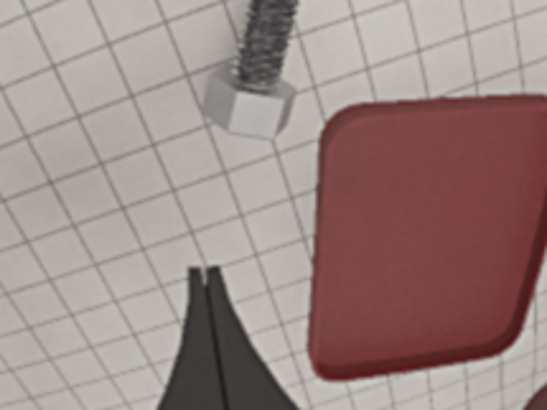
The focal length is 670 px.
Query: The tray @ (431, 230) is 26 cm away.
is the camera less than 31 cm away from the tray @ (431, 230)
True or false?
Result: True
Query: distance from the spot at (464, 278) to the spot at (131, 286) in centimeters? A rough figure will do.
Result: As the crow flies, the spot at (464, 278) to the spot at (131, 286) is 14 cm.
